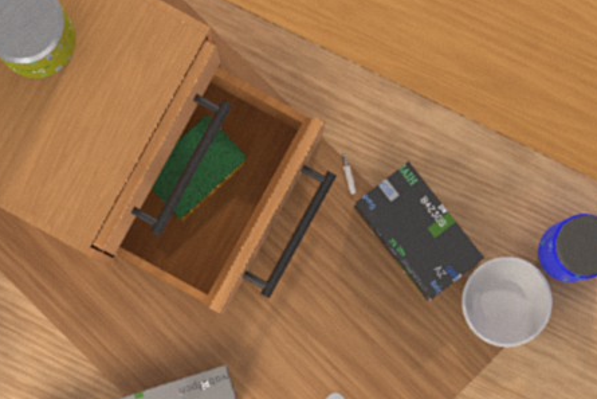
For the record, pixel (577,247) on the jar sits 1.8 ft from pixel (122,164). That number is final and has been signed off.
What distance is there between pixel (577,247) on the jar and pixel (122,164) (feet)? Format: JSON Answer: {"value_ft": 1.8}
